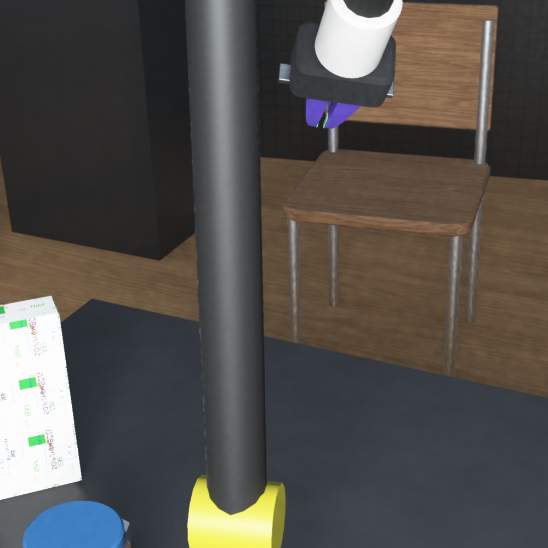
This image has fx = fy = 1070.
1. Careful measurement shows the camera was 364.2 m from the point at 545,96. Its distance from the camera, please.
It looks closer to 364.2cm, so I'd double-check that 364.2 m.
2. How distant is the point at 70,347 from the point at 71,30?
195.8cm
